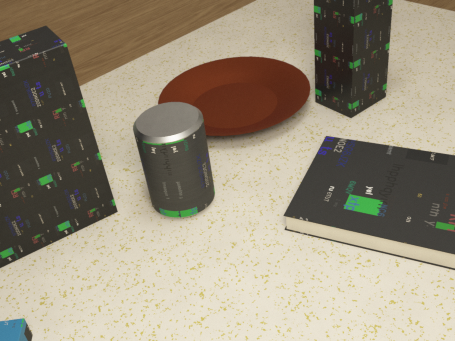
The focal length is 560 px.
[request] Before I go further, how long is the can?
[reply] 126 mm
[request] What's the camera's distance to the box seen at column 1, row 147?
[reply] 537 mm
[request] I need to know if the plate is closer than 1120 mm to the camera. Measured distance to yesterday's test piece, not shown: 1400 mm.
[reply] yes
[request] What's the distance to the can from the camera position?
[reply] 567 mm
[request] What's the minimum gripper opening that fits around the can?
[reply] 71 mm
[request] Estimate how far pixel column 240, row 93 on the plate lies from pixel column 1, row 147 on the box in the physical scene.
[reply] 382 mm
